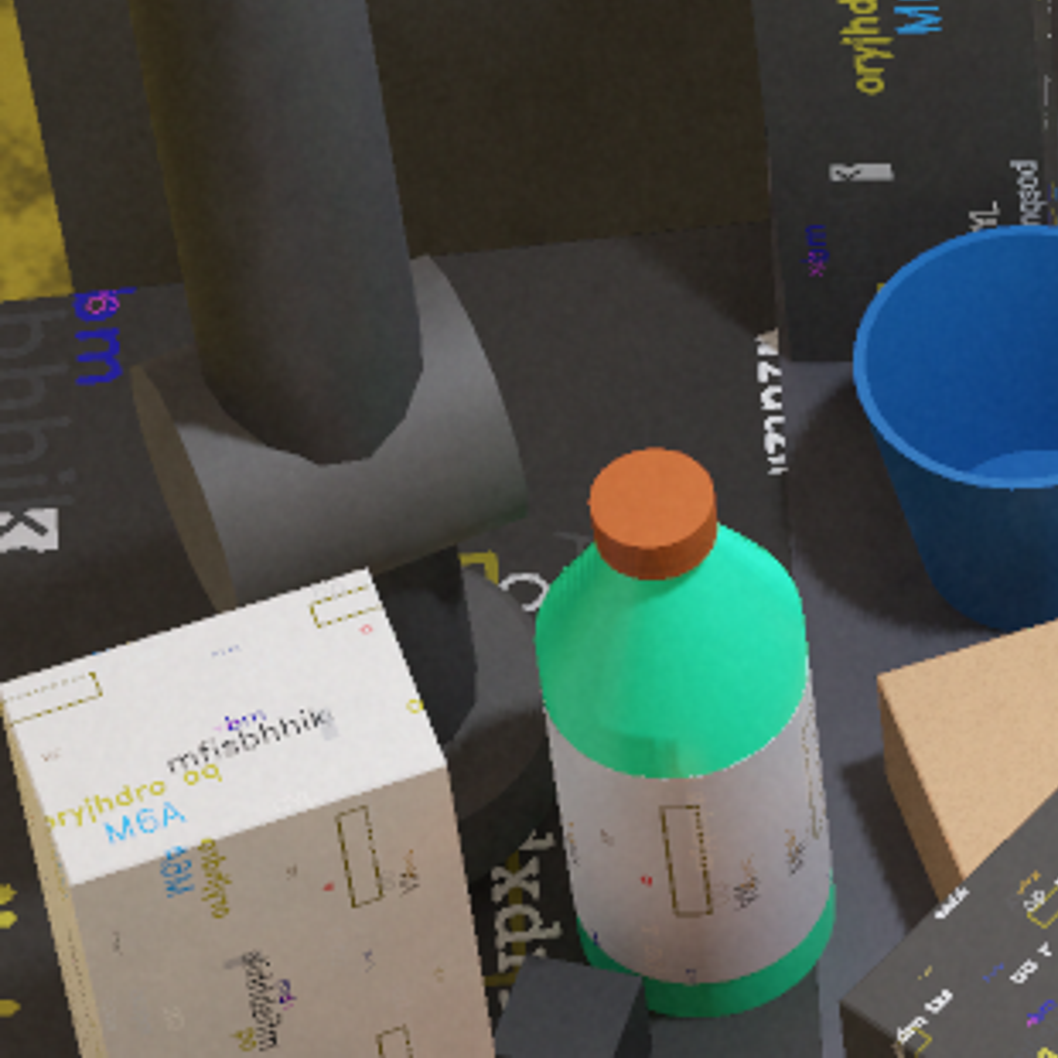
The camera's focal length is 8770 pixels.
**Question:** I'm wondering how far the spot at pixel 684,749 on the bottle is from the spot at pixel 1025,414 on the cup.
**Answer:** 0.7 feet

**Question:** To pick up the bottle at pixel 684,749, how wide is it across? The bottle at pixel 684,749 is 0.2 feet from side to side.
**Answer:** 0.2 feet

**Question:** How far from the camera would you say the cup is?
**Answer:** 7.2 feet

